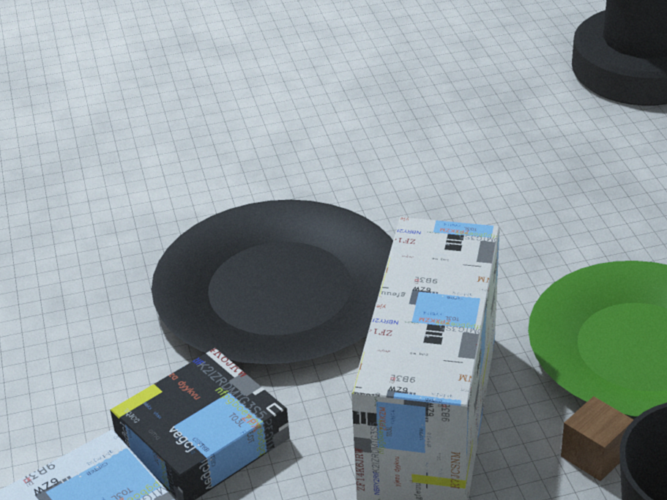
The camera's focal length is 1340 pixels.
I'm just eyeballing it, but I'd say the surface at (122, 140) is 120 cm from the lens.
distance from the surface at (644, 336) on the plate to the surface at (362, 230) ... 23 cm
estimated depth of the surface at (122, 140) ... 116.2 cm
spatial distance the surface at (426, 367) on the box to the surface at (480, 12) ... 61.9 cm
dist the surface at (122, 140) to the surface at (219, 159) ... 9.2 cm
